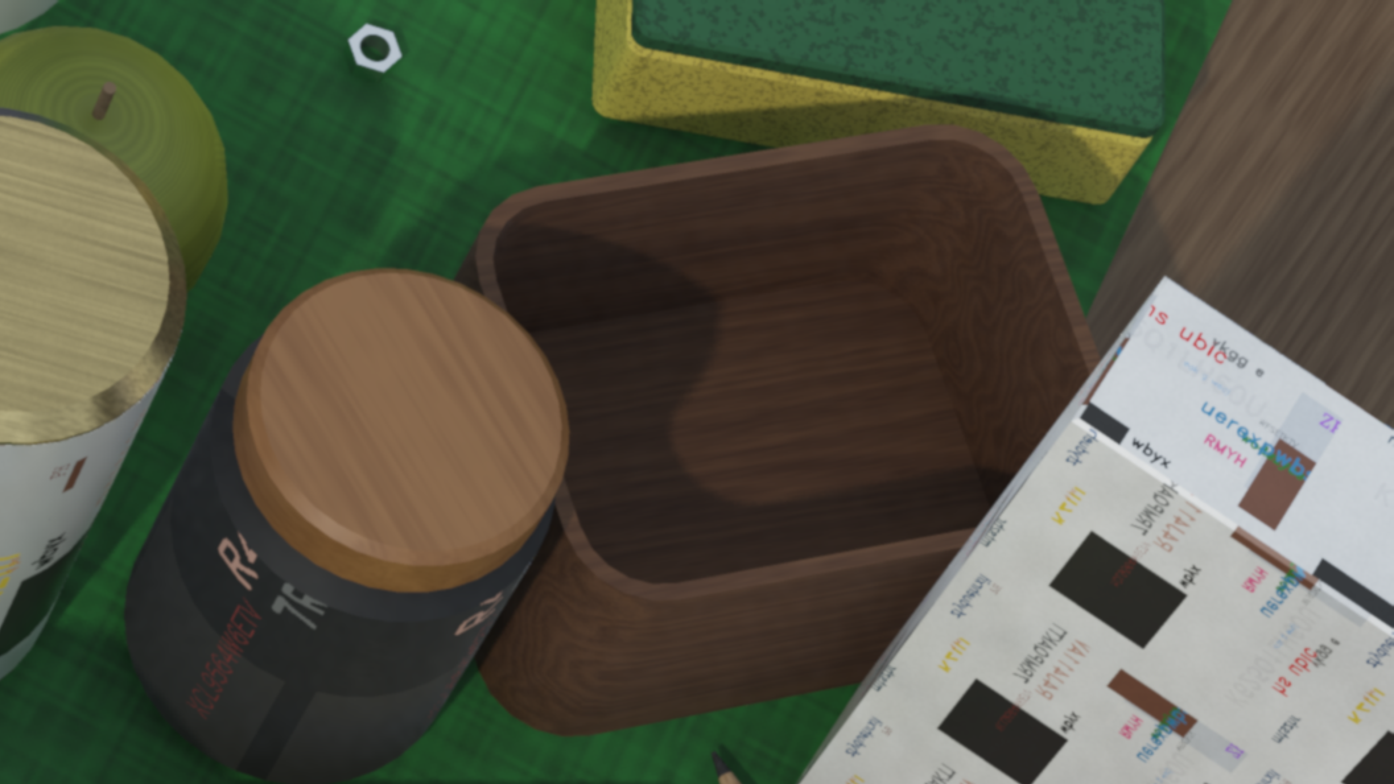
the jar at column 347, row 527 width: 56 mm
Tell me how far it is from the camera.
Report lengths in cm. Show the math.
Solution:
Real size ≈ 5.6 cm, as given
Edges: (191, 449), (503, 605)
Size in pixels = √((503 - 191)² + (605 - 449)²) = 349 px
Focal length ≈ 6620 px
Distance = focal length · real size / size in pixels = 6620 · 5.6 / 349 = 106.2 cm
